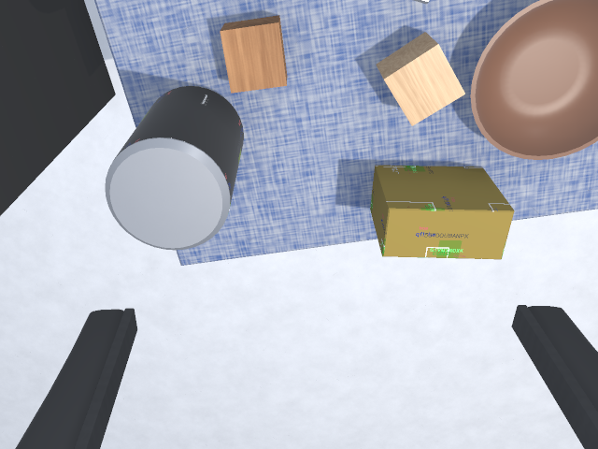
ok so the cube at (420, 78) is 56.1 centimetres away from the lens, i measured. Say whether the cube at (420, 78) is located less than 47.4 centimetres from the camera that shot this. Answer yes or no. No.
